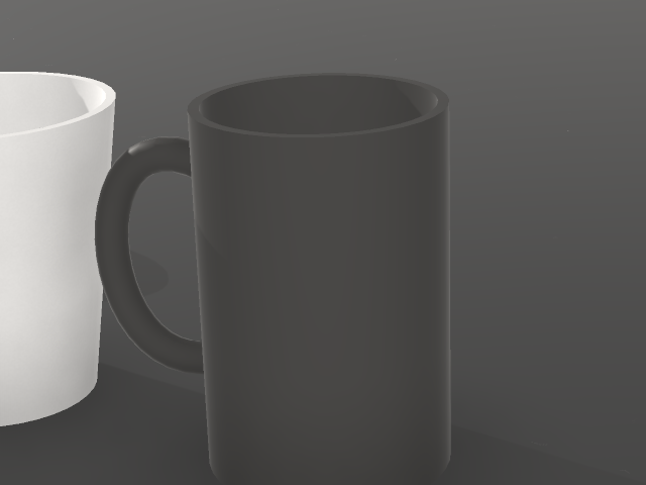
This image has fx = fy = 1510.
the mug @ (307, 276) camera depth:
38.2 cm.
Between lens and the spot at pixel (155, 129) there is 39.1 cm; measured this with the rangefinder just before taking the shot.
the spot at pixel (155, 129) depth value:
39.1 cm.
